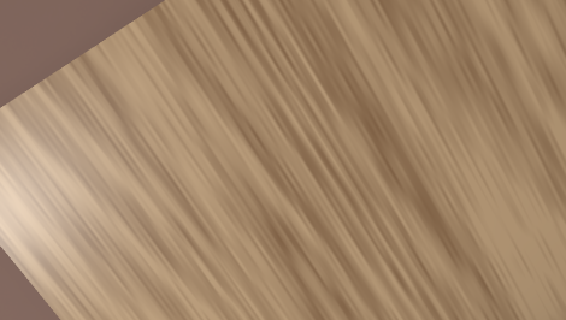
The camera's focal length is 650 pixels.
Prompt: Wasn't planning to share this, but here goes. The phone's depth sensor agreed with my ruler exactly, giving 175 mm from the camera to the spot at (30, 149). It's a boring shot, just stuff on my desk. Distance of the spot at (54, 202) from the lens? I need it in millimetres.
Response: 179 mm

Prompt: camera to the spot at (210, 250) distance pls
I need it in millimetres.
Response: 183 mm

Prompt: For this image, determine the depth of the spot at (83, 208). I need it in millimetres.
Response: 180 mm

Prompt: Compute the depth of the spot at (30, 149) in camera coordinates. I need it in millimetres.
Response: 175 mm

